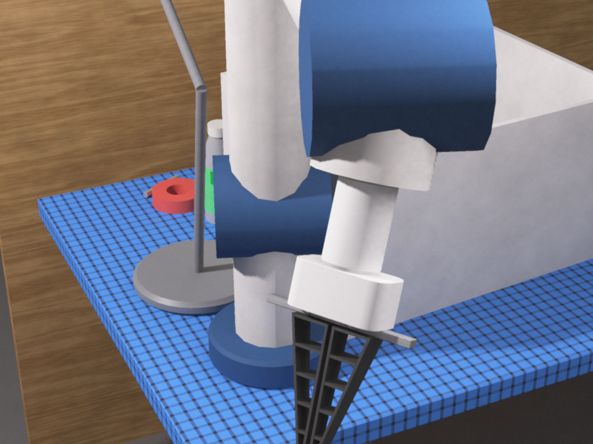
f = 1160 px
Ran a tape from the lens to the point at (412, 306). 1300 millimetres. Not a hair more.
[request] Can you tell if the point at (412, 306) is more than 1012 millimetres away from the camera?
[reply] yes
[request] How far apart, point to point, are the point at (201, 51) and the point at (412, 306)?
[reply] 771 millimetres
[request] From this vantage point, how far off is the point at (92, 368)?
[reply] 2092 millimetres
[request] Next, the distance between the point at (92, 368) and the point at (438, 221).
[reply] 1014 millimetres
